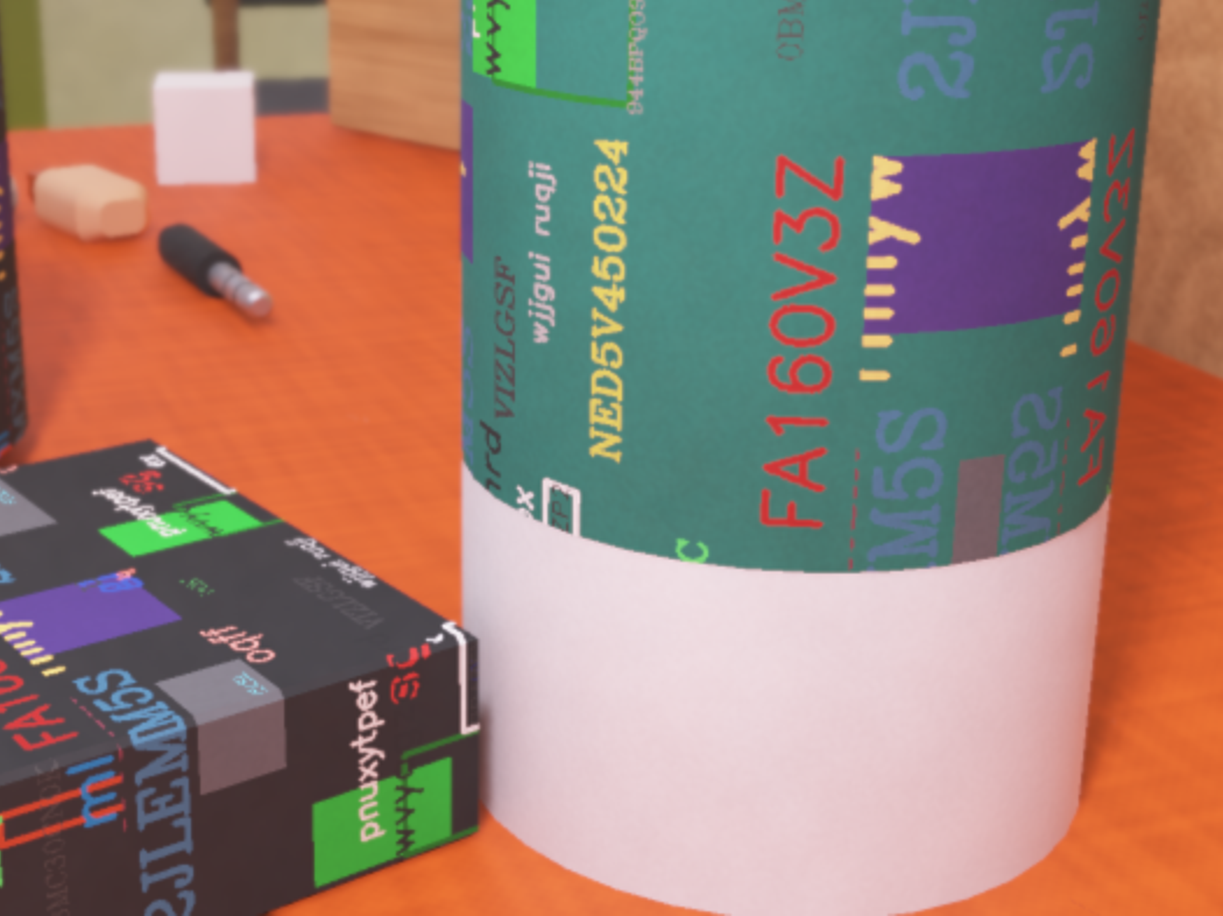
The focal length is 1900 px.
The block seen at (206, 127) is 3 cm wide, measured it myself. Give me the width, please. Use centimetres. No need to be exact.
3 cm
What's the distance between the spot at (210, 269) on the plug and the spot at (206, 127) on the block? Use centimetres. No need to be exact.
15 cm
